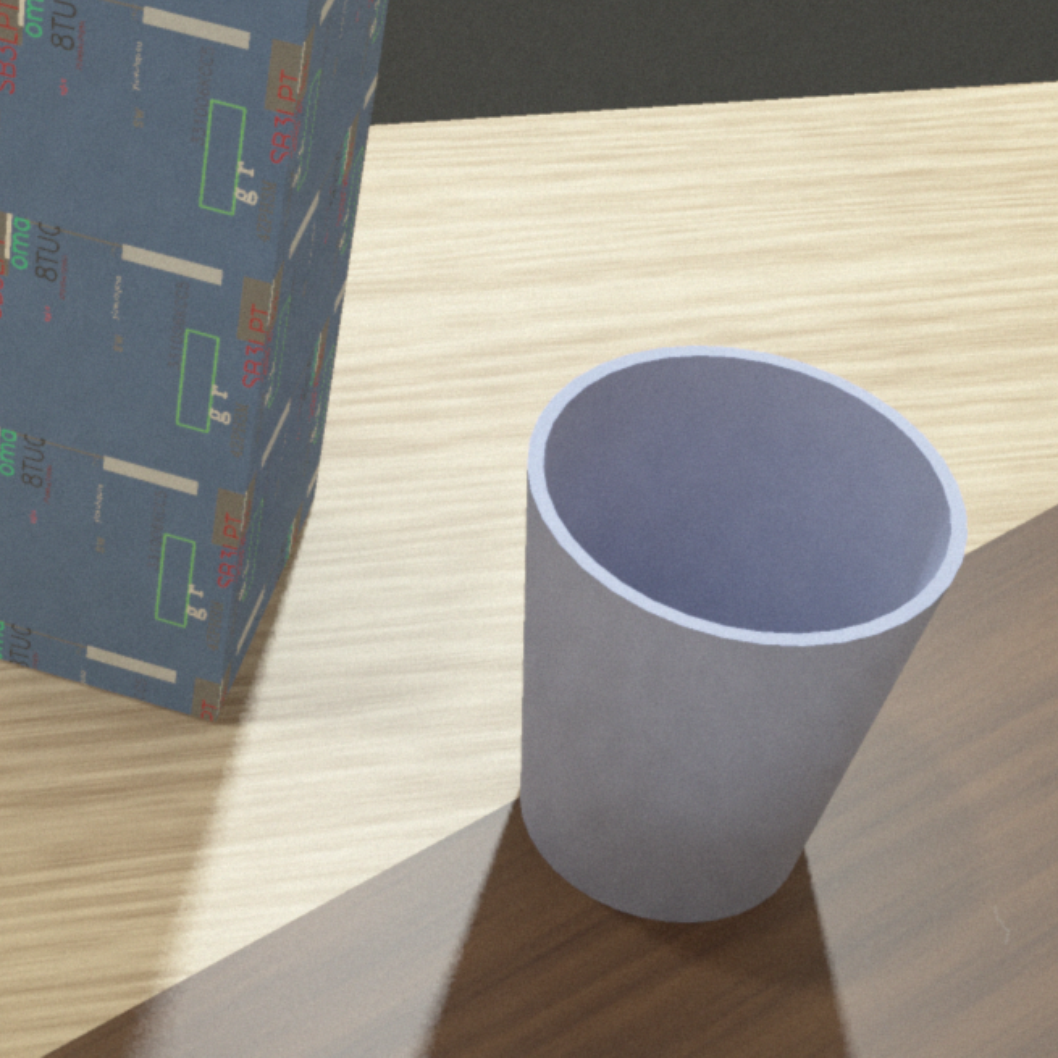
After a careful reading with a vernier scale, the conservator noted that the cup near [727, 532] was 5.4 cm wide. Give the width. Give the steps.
Real size = 5.4 cm (your figure)
There's nothing to calculate: the width is 5.4 cm.
